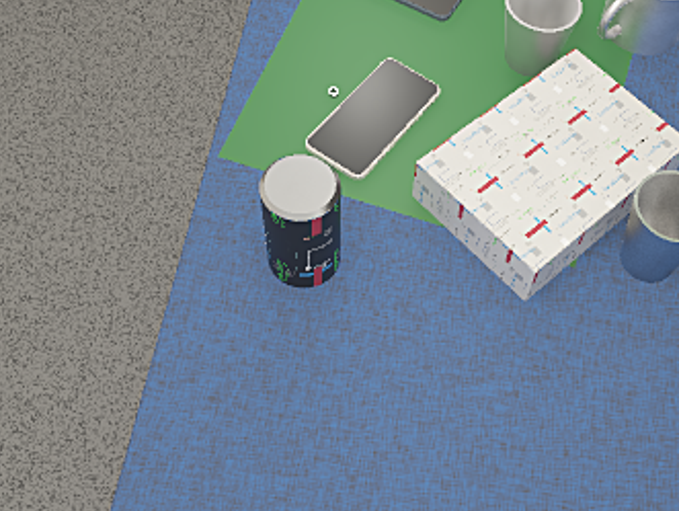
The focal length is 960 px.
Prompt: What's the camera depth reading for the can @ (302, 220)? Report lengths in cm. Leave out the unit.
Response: 78

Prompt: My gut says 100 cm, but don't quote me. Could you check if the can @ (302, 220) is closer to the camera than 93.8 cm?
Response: yes

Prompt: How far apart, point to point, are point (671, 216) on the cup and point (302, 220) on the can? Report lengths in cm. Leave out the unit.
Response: 35.5

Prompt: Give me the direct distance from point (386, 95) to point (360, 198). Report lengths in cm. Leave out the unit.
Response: 12.4

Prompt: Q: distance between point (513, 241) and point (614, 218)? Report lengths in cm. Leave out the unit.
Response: 12.3

